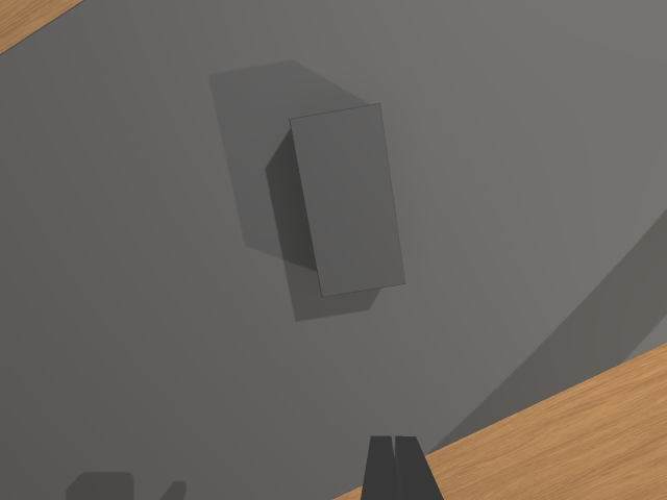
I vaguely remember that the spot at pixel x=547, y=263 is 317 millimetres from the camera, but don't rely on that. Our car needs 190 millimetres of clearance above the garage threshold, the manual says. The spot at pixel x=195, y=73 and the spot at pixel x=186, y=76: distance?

It comes to 9 millimetres.

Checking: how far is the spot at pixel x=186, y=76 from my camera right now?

421 millimetres, roughly.

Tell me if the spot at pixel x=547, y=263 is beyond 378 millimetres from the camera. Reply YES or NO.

YES

